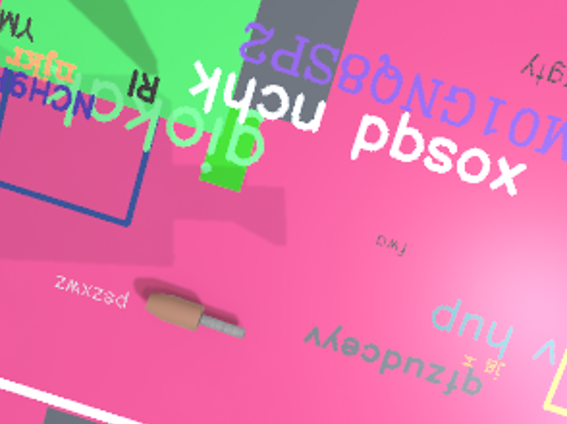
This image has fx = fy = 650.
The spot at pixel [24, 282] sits 252 millimeters from the camera.
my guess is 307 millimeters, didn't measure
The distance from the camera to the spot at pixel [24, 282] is 252 millimeters.
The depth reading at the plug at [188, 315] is 239 millimeters.
